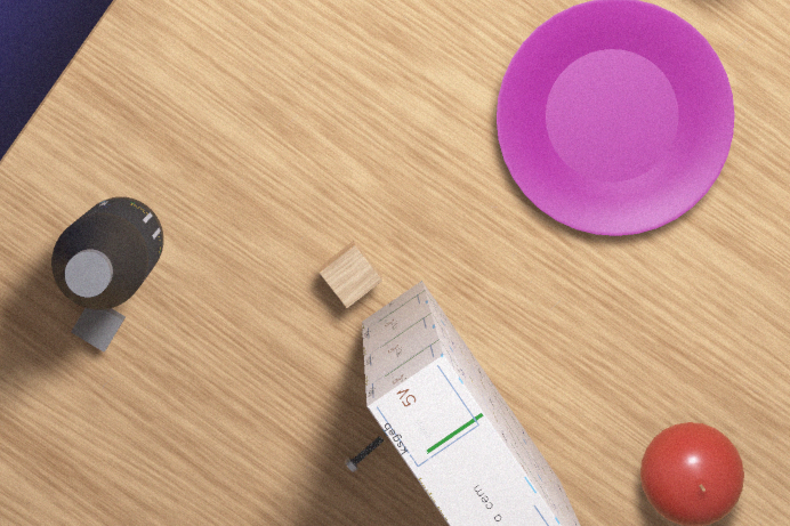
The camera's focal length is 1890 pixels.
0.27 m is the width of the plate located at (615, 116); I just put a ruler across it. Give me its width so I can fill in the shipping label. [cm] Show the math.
Actual size ≈ 27.0 cm (given)
No estimate is needed, so the answer is 27.0 cm.
